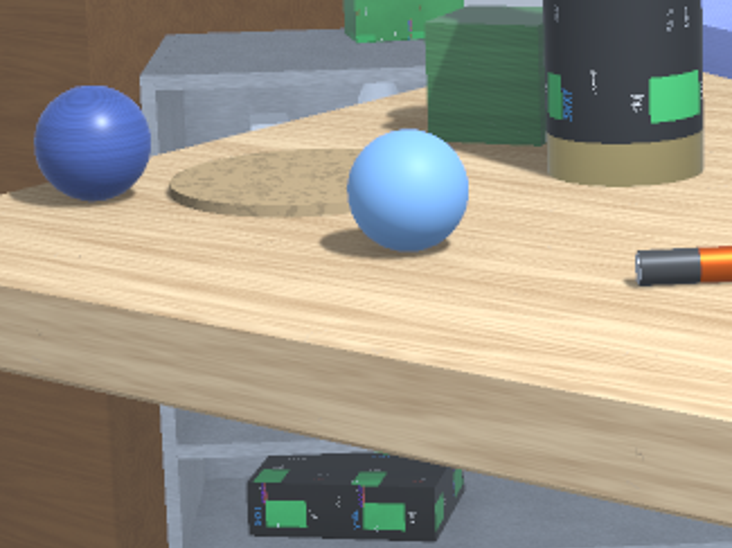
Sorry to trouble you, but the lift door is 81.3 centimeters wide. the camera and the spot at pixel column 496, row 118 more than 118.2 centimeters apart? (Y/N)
N
